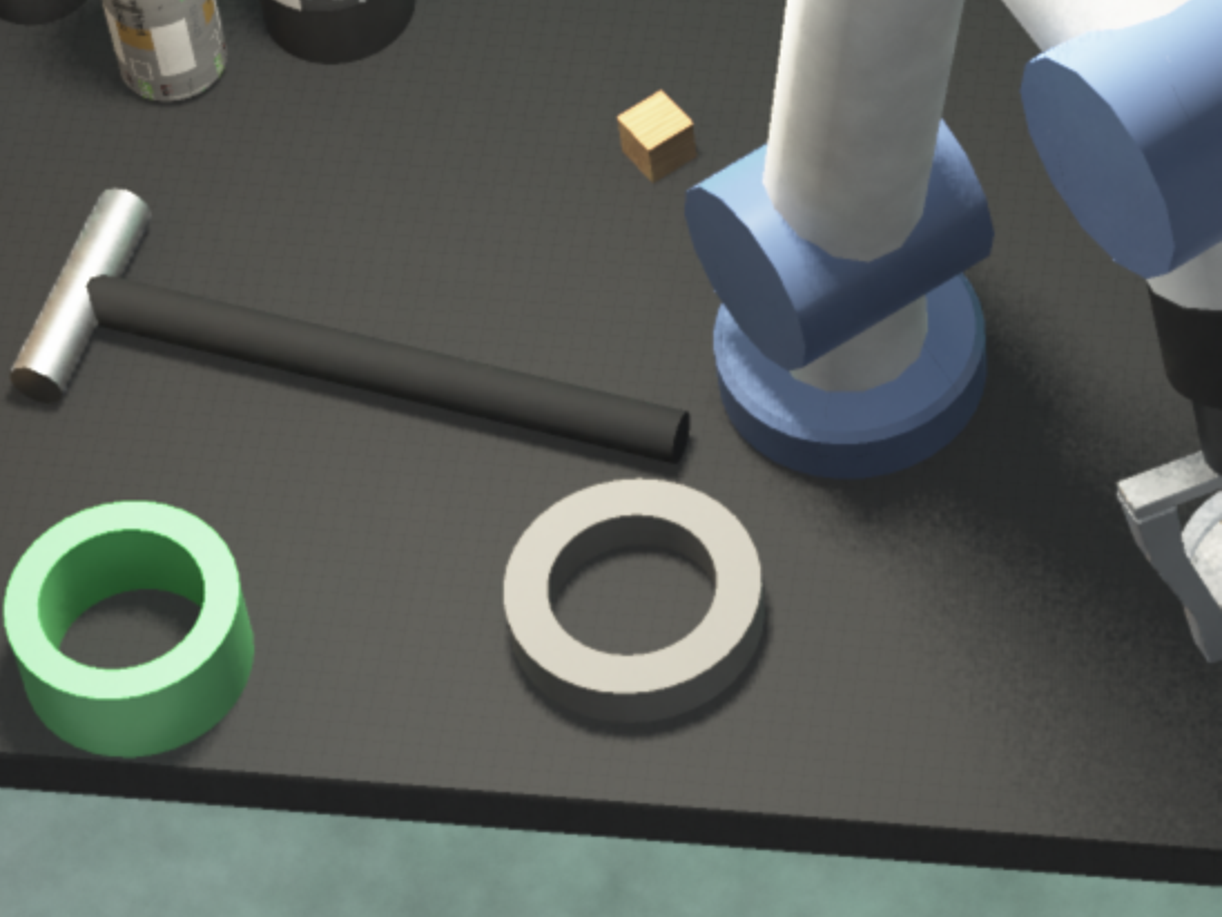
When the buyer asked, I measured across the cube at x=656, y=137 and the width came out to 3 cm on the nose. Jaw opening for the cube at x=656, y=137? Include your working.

True size = 3.0 cm (given)
No estimate is needed, so the answer is 3.0 cm.
